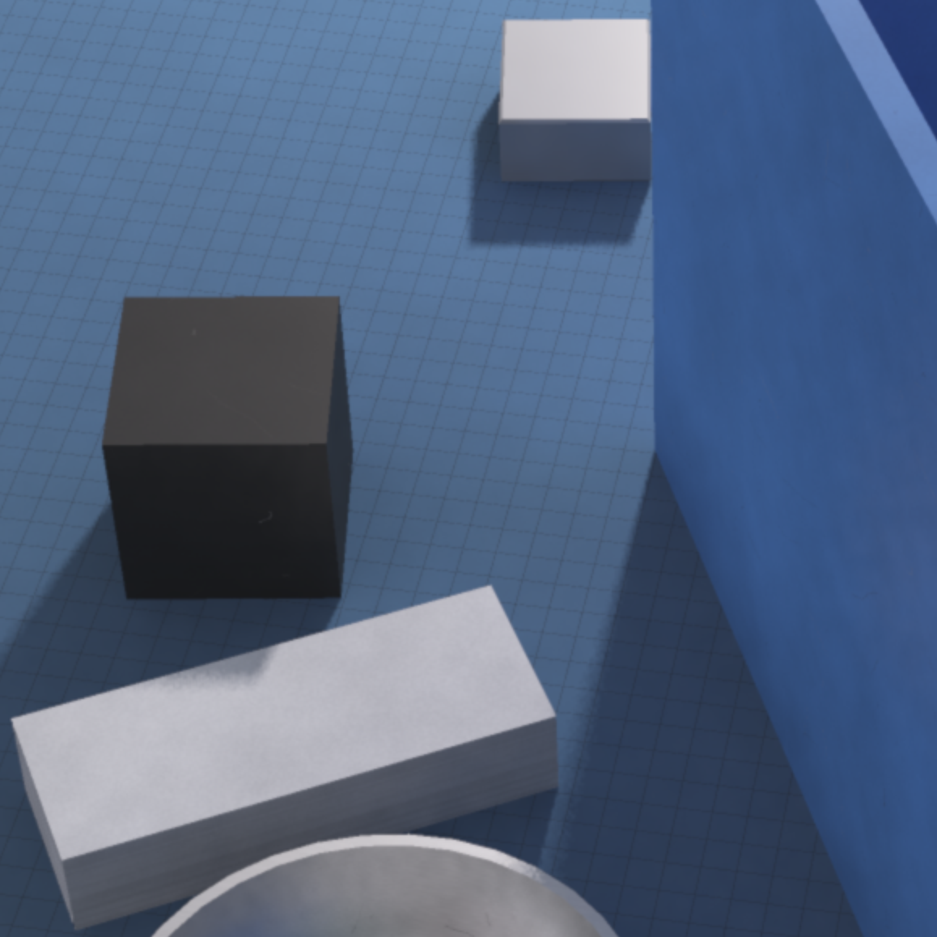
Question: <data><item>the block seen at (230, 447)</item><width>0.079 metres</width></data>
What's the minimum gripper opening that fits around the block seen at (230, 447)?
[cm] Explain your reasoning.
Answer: Physical span ≈ 7.9 cm, as given
So the width is 7.9 cm.
